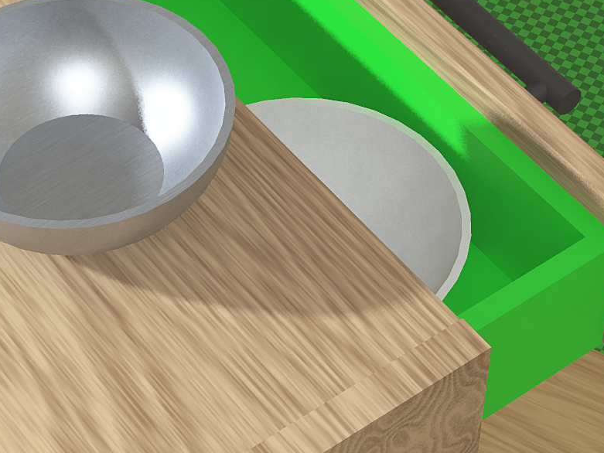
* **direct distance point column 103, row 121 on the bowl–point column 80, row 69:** 1.8 centimeters
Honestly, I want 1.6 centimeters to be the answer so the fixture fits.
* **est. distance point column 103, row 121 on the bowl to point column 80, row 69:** 1.8 centimeters
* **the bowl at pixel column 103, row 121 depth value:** 62 centimeters
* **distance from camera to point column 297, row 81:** 74.5 centimeters
